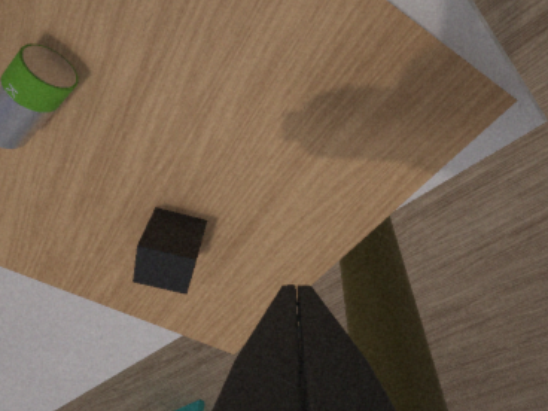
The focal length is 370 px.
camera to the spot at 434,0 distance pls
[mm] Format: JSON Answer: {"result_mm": 155}
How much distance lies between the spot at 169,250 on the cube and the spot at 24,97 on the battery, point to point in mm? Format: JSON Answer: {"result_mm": 104}
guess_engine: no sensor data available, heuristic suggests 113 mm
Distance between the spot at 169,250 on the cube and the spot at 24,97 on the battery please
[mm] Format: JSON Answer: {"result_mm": 104}
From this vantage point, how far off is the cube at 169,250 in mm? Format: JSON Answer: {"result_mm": 215}
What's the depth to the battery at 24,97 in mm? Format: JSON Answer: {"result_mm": 164}
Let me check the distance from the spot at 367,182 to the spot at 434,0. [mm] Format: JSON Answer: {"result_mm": 98}
